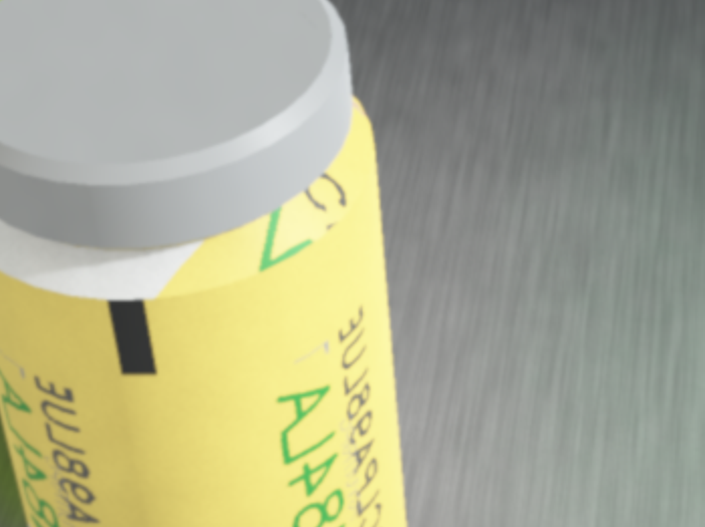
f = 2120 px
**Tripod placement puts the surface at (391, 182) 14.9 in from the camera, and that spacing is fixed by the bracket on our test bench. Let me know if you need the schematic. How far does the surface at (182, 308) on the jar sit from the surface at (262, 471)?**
1.2 in

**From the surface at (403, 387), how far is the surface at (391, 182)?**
It comes to 2.1 in.

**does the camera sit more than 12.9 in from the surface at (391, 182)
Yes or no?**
Yes

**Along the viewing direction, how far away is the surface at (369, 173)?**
The depth is 10.2 in.

